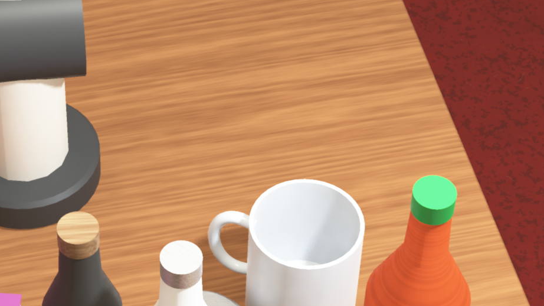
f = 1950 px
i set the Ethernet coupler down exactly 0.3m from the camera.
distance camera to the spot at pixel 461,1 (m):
2.84
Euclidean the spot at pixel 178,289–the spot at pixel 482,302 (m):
0.36
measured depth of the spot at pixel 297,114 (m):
1.78
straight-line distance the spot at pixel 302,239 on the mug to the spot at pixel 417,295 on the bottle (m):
0.28
